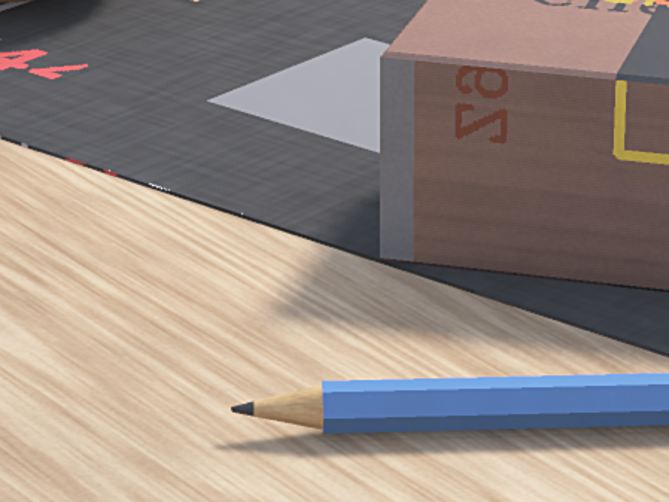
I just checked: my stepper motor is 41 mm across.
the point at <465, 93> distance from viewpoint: 488 mm.
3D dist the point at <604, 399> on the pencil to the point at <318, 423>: 41 mm.
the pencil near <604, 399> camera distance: 444 mm.
